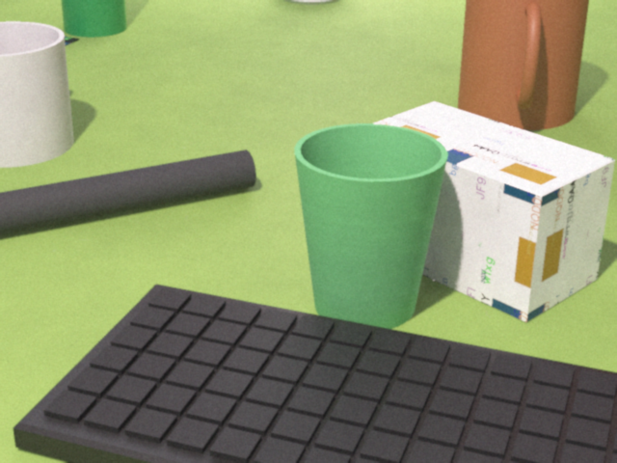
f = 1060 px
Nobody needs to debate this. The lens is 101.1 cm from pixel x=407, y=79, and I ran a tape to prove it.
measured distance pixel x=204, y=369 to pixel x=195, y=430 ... 5 cm.
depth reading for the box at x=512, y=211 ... 59.7 cm.
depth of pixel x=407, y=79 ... 101.1 cm.
